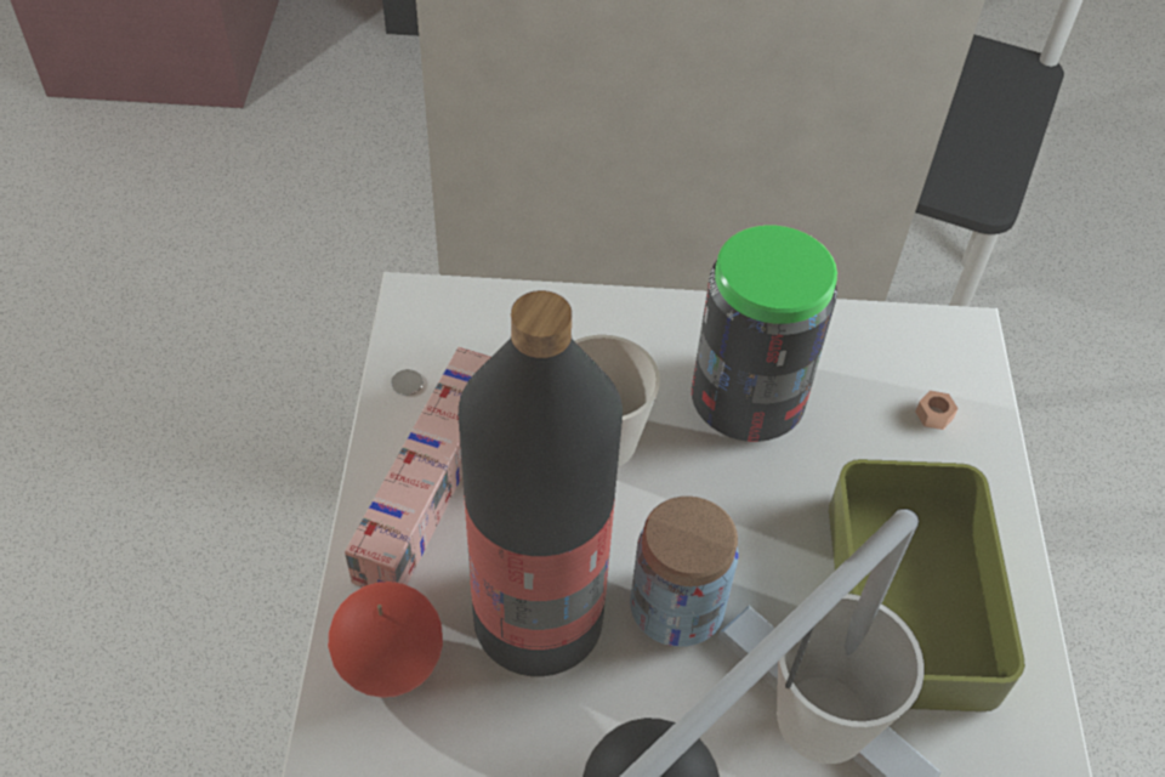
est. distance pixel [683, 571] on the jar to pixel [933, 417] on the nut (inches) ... 11
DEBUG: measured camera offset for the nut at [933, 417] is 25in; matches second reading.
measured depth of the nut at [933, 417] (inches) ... 25
